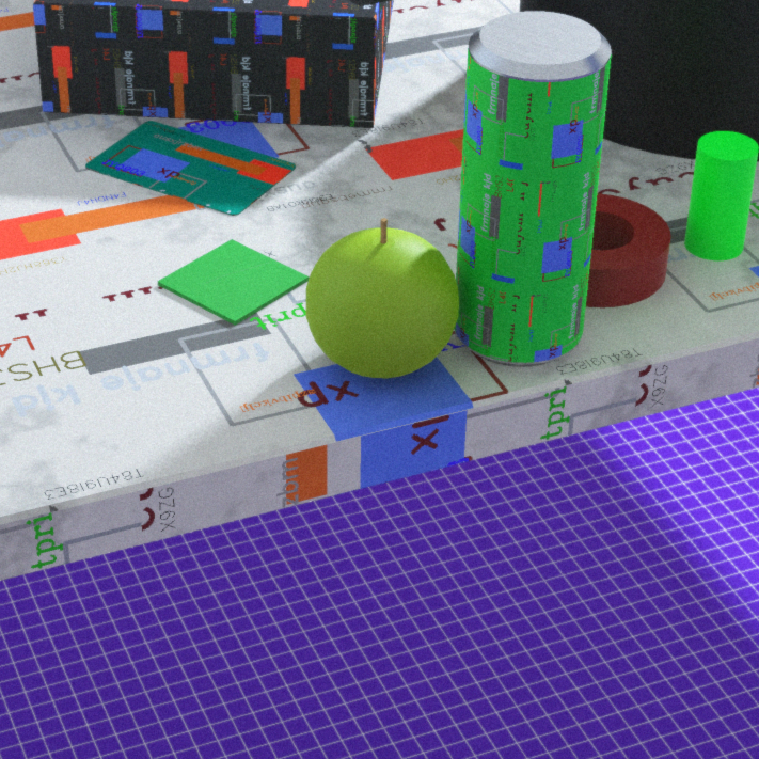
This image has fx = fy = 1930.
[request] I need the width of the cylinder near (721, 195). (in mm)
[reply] 25
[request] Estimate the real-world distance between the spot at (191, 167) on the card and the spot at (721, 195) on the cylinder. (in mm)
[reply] 247
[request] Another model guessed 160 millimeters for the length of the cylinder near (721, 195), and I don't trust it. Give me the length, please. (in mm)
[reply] 56
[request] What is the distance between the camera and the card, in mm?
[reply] 906
